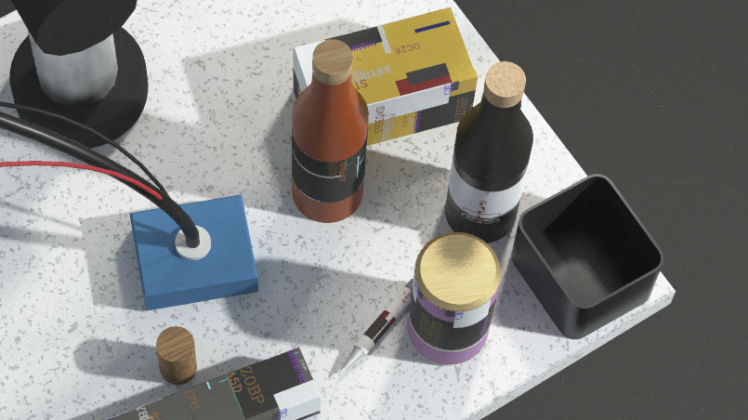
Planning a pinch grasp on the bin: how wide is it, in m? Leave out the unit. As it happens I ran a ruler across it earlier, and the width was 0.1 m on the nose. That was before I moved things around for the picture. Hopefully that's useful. 0.1
